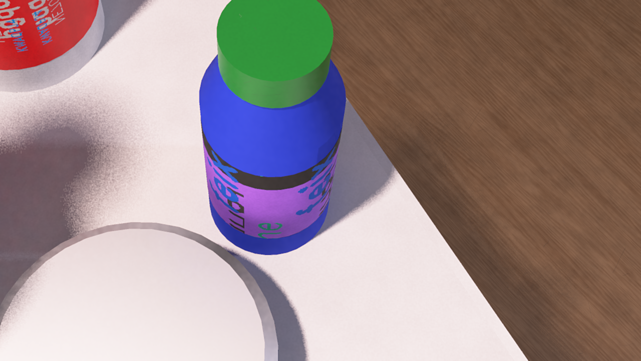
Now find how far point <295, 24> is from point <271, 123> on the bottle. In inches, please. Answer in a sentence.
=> The segment joining point <271, 123> on the bottle and point <295, 24> has a length of 1.1 inches.
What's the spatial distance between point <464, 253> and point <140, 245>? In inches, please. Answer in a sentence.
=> Taking depth into account, point <464, 253> and point <140, 245> are 59.6 inches apart.
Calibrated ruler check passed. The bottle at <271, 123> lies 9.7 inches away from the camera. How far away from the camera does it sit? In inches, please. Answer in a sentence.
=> Measured from the camera, the bottle at <271, 123> is 9.7 inches away.
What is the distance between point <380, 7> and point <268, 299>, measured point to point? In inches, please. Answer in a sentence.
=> Between point <380, 7> and point <268, 299>, the distance is 68.5 inches.
